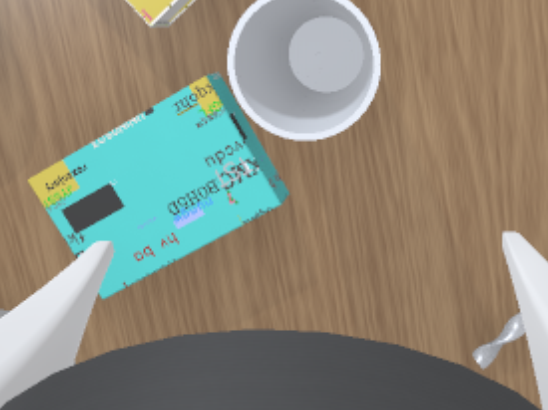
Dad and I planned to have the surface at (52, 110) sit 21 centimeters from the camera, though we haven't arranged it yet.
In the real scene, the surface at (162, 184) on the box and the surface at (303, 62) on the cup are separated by 9.8 centimeters, point to point.
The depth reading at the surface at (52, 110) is 39.8 centimeters.
